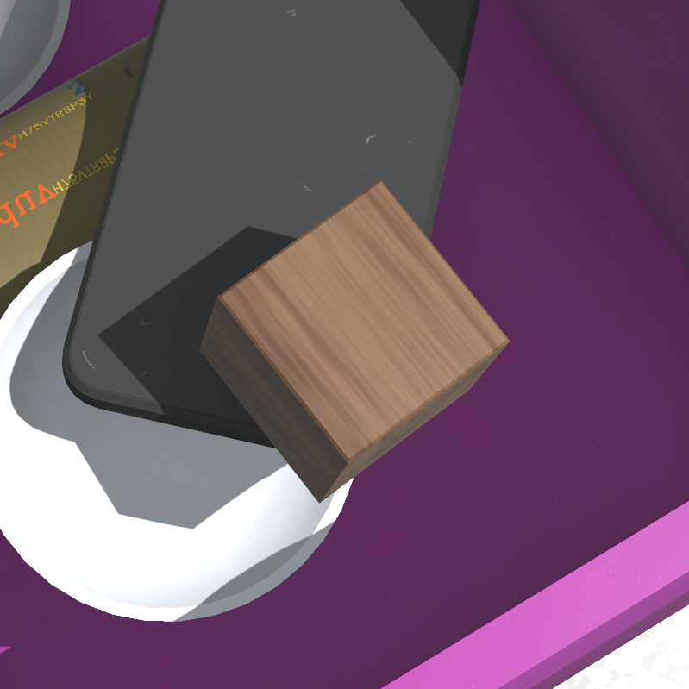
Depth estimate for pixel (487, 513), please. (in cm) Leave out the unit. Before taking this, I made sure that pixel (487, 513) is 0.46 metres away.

46

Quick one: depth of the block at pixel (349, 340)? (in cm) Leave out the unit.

34.6

